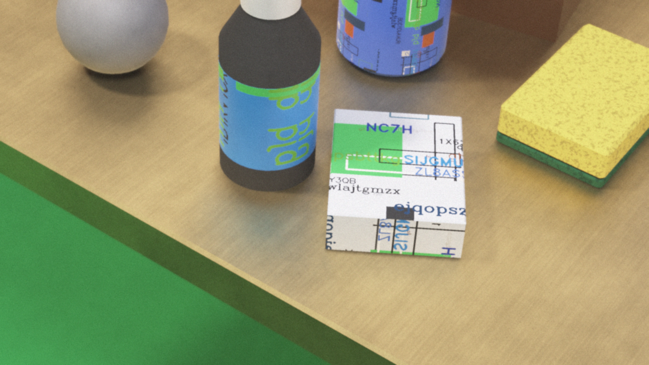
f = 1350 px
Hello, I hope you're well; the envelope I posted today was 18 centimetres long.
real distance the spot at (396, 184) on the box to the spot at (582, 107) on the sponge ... 12.5 centimetres
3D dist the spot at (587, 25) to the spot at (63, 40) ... 30.6 centimetres
